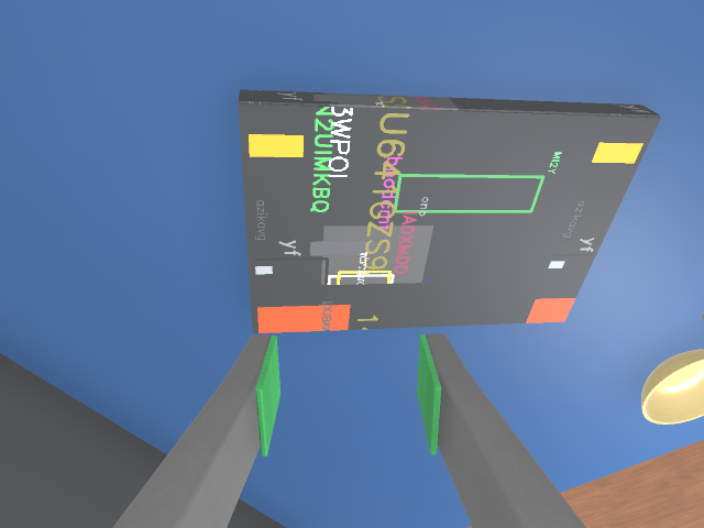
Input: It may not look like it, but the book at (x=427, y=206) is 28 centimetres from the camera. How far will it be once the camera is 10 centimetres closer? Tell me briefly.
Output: It works out to 18 centimetres.
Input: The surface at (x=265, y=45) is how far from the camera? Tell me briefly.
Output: The camera sees the surface at (x=265, y=45) at a depth of 23.3 centimetres.
